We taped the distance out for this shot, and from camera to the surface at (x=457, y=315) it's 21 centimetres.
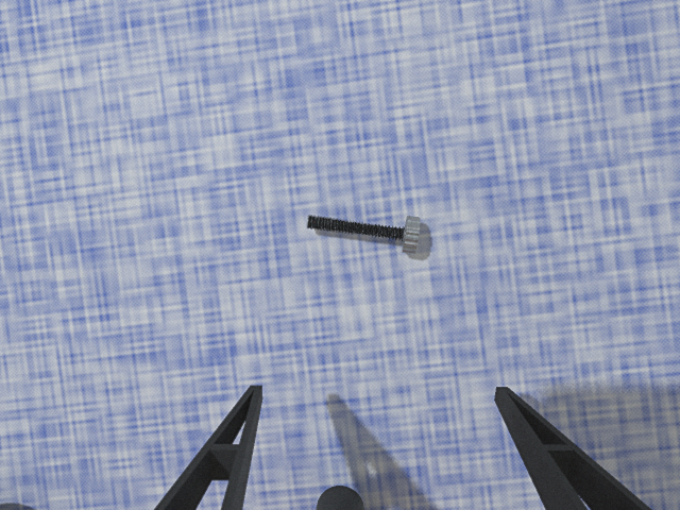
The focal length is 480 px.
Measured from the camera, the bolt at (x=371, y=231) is 20 centimetres away.
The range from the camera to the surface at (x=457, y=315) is 21 centimetres.
